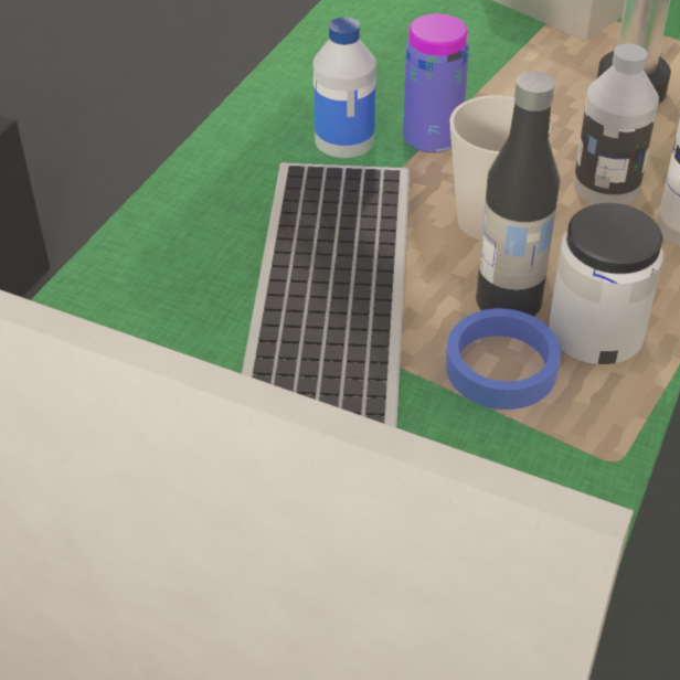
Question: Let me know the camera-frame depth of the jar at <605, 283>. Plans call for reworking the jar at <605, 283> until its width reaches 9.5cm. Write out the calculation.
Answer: True span ~ 8.0 cm
Edge pixels: (556, 272), (653, 294)
Span in the image = sqrt((653 - 556)**2 + (294 - 272)**2) = 99 px
Focal length ~ 1200 px
Depth = focal length * true span / span in the image = 1200 * 8.0 / 99 = 97.0 cm
